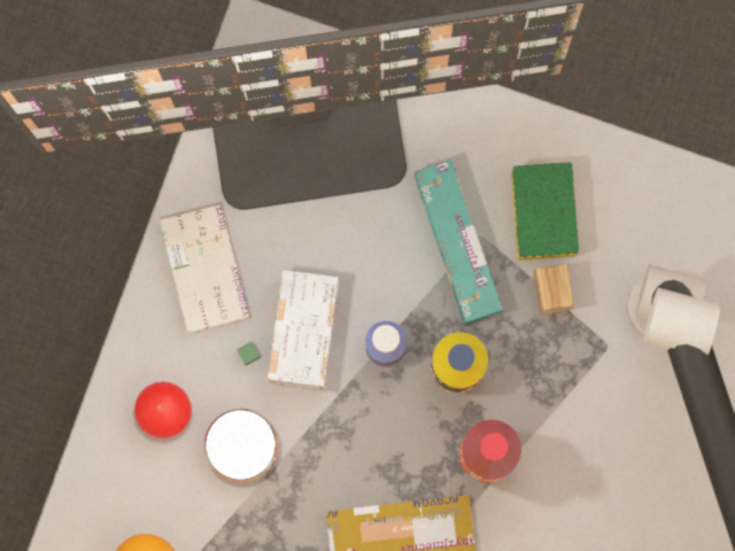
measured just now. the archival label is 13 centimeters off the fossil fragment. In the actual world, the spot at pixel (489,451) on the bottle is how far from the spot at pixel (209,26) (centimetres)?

about 112 centimeters

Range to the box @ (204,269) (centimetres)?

about 296 centimeters

